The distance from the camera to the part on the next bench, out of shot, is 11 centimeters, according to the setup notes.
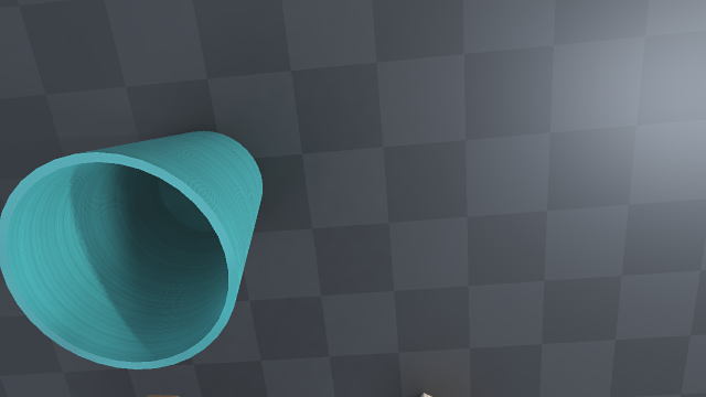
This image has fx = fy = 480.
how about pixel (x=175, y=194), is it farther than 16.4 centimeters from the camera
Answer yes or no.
yes
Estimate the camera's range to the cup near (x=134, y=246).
around 21.2 centimeters
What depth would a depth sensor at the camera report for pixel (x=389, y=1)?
around 21.1 centimeters
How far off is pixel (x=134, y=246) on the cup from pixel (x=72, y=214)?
around 3.6 centimeters
